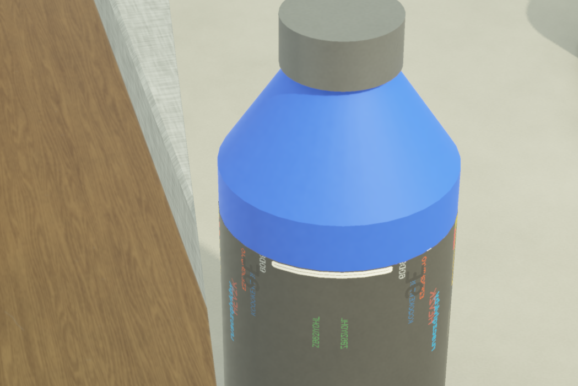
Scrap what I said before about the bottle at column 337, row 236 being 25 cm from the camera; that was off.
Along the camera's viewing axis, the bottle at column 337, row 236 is 35.3 cm out.
